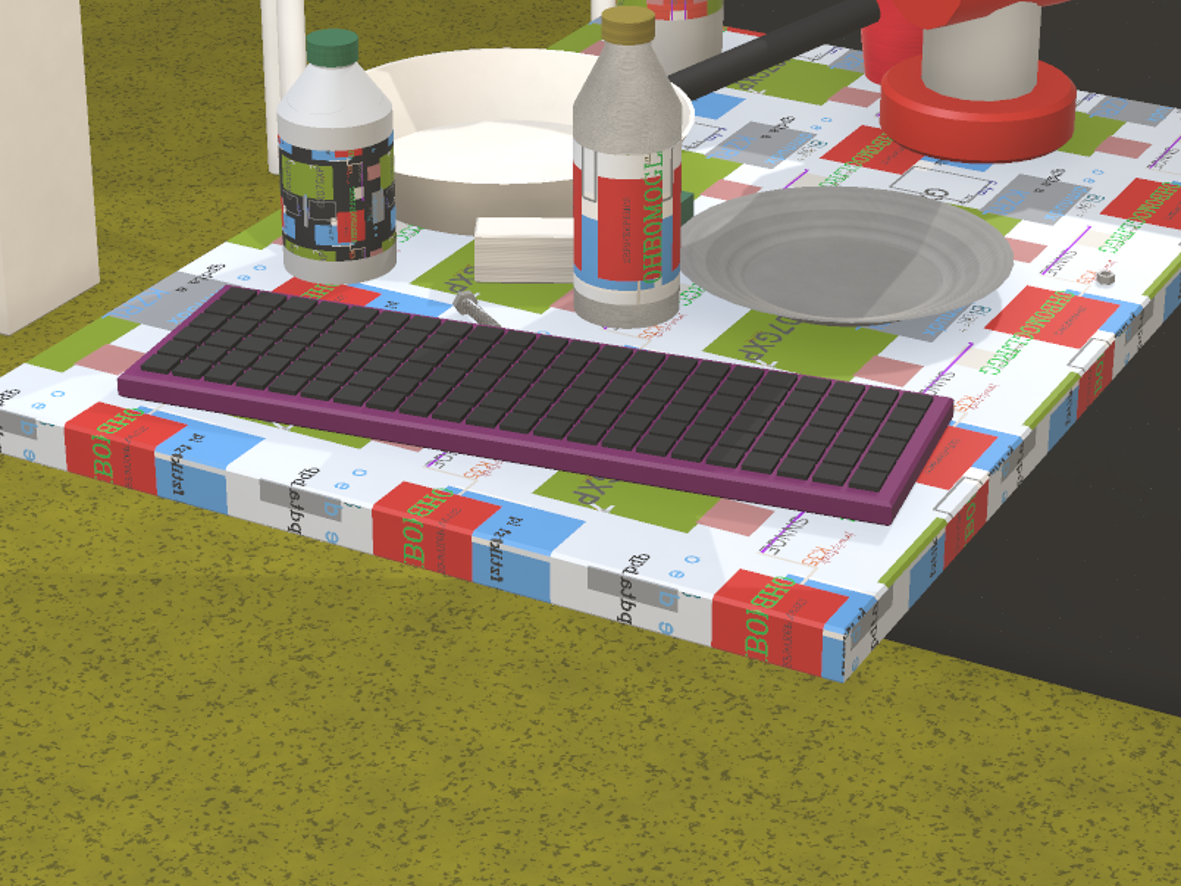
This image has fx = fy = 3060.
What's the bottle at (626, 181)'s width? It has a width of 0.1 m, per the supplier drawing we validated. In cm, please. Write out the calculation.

Physical span ≈ 10.0 cm (your figure)
Answer: 10.0 cm
